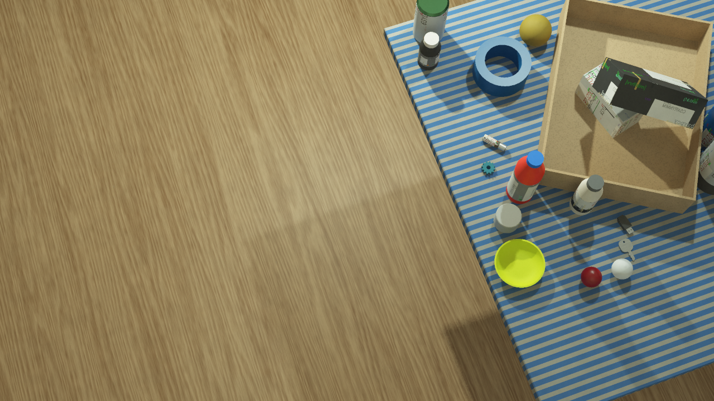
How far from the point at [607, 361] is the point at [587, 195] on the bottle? ~0.31m
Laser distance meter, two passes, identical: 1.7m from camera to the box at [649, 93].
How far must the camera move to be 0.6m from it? That comes to 1.1m.
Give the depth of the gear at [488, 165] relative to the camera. 1.83m.
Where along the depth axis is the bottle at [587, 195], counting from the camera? The camera is 1.72m from the bottle at [587, 195].
